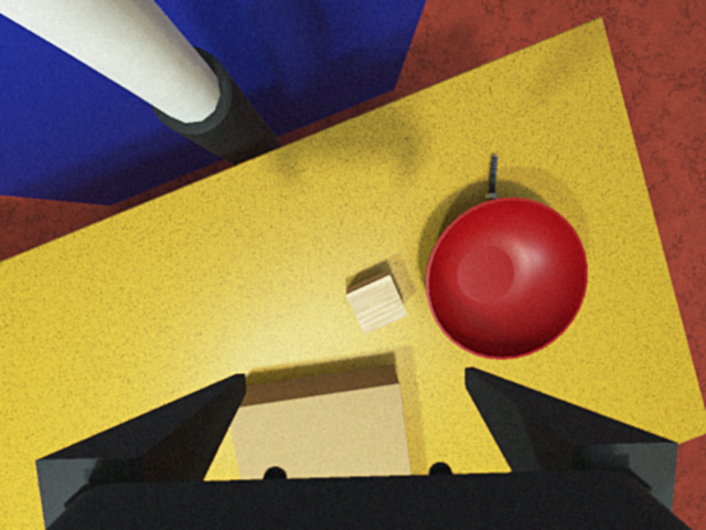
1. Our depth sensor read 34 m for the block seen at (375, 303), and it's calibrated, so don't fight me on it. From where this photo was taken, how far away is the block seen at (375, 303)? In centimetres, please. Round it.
That 34 m doesn't fit this picture. I'd estimate 34 cm.
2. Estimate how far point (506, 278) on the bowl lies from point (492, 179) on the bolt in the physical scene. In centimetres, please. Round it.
About 12 cm, straight-line.
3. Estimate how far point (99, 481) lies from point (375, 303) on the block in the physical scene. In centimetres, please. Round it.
Close to 28 cm.
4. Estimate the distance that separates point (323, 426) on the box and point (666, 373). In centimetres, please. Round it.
About 45 cm apart.
